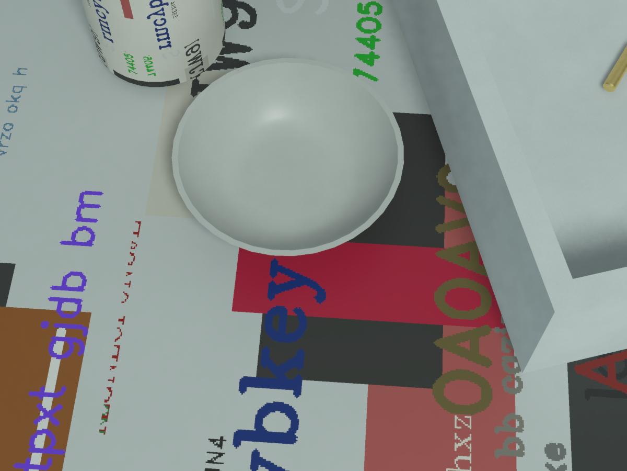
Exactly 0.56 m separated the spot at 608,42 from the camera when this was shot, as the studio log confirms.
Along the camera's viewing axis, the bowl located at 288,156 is 0.526 m out.
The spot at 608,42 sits 0.56 m from the camera.
